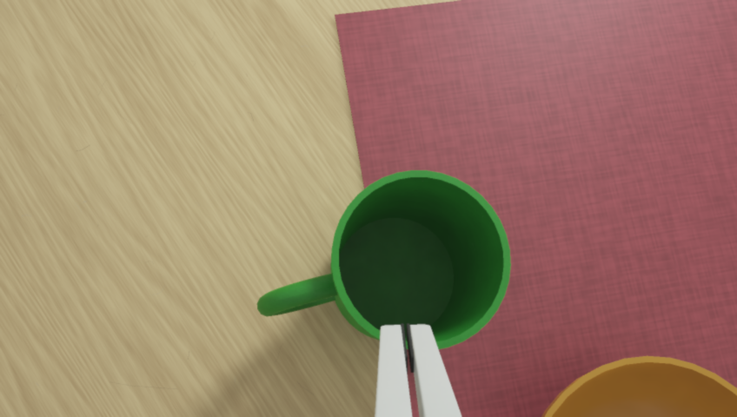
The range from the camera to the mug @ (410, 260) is 12.6 in.
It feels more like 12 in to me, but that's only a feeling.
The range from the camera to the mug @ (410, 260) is 12.6 in.
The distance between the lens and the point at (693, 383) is 11.4 in.
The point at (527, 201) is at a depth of 13.2 in.
